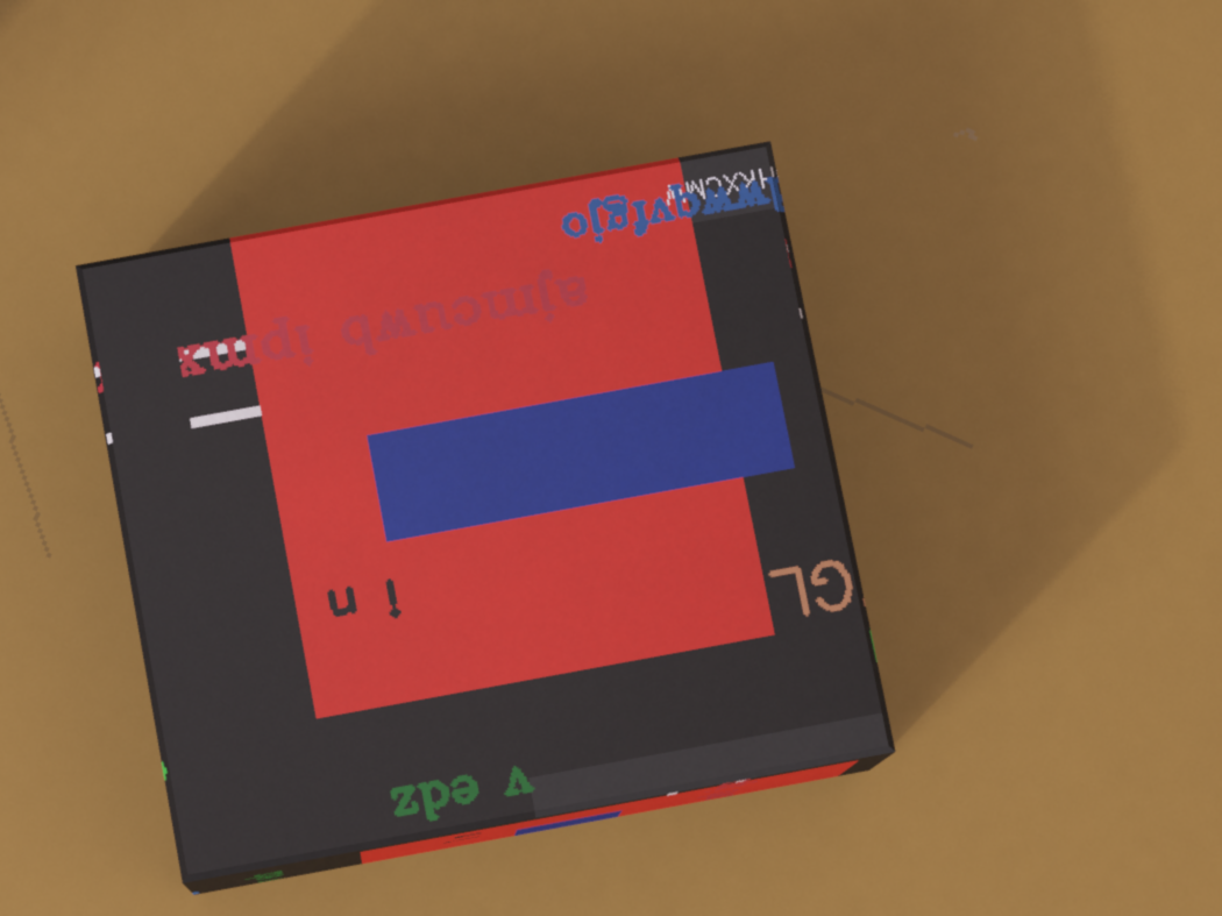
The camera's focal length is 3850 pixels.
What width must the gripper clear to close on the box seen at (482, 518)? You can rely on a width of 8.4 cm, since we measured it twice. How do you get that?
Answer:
Real size = 8.4 cm, as given
There's nothing to calculate: the width is 8.4 cm.
